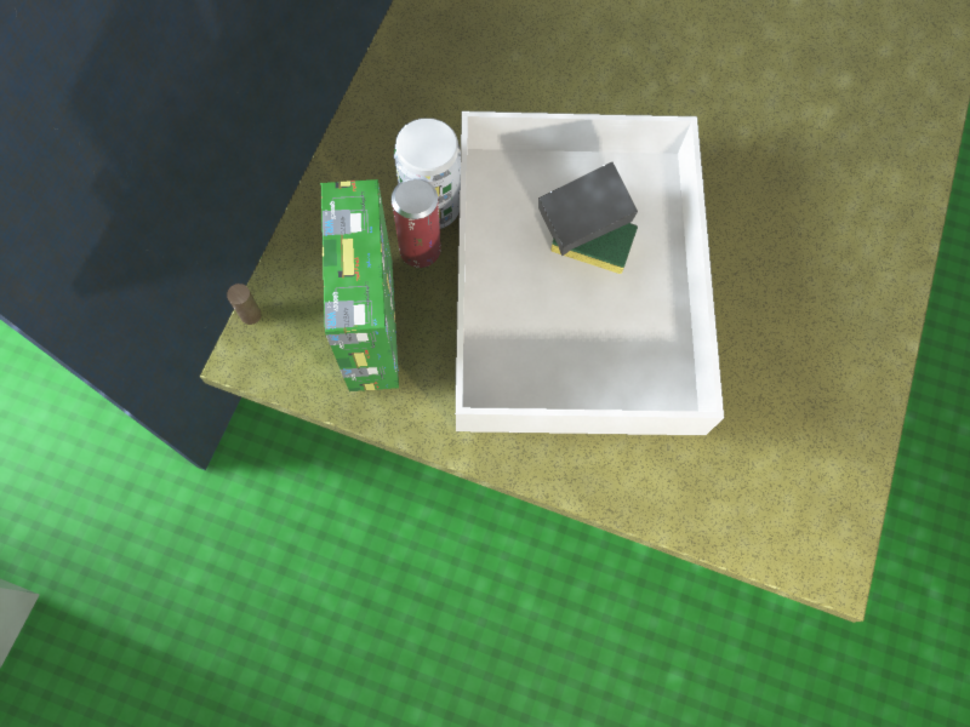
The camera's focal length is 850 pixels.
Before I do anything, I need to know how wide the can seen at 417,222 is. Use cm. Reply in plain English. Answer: The physical width of the can seen at 417,222 comes out to 5.1 centimeters.
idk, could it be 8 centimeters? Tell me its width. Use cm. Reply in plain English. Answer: The can seen at 417,222 measures 5.1 centimeters across.
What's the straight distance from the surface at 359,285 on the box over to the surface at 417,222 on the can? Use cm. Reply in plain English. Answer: From the surface at 359,285 on the box to the surface at 417,222 on the can it is 14.5 centimeters.
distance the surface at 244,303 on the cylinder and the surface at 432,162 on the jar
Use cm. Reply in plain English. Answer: Straight-line distance, the surface at 244,303 on the cylinder to the surface at 432,162 on the jar: 27.5 centimeters.
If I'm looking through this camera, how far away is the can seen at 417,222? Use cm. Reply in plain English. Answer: The range from the camera to the can seen at 417,222 is 96.9 centimeters.
